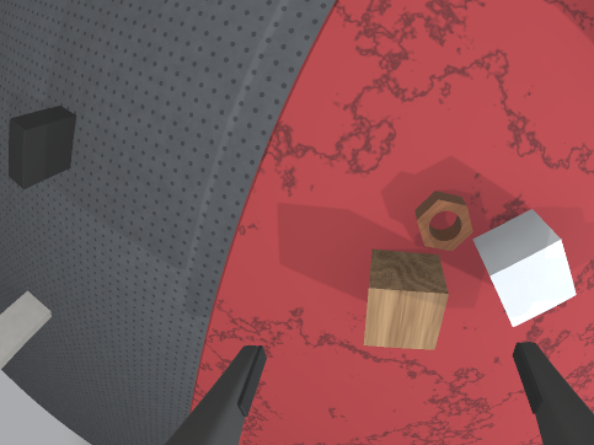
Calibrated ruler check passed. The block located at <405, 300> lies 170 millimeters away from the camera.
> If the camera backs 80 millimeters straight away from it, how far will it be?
250 millimeters.
